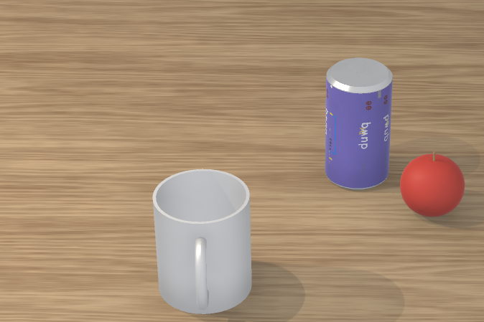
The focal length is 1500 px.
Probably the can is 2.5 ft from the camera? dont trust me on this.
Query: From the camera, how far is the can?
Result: 4.9 ft, roughly.
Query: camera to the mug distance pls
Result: The depth is 4.3 ft.
